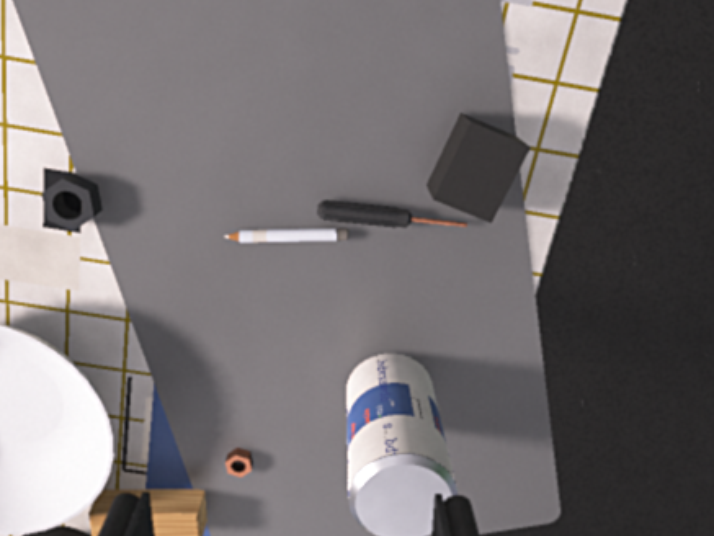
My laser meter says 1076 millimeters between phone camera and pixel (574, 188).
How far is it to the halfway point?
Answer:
538 millimeters
